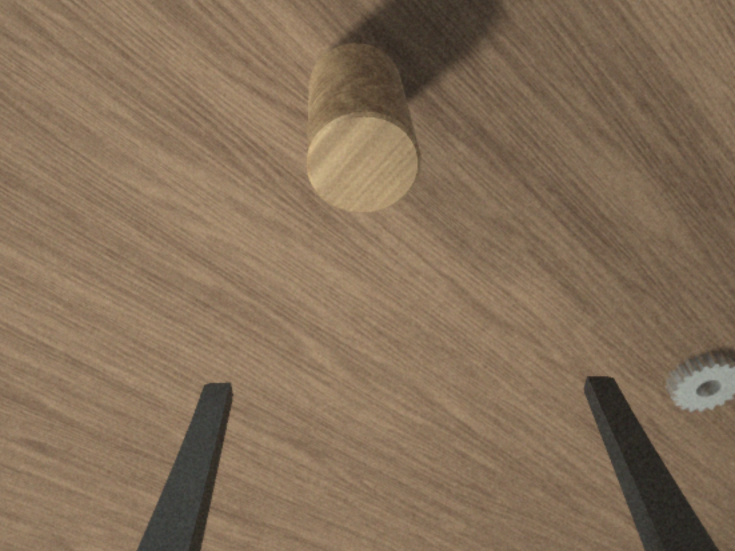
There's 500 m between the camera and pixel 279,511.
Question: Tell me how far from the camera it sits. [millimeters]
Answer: About 498 mm, going by the photo. Is 500 m a typo?

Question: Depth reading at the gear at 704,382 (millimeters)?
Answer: 432 mm

